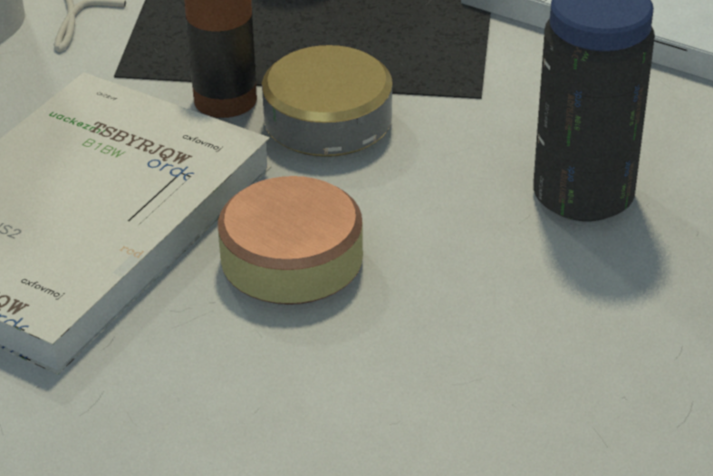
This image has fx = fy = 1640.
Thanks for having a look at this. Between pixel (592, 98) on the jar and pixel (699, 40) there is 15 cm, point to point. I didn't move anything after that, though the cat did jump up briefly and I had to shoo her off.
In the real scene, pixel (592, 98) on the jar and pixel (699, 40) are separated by 15 cm, point to point.
